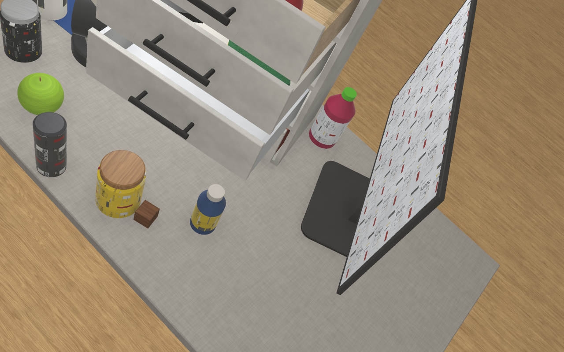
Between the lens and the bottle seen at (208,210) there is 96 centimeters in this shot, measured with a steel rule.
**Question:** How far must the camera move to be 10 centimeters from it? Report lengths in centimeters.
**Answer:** That comes to 86 centimeters.

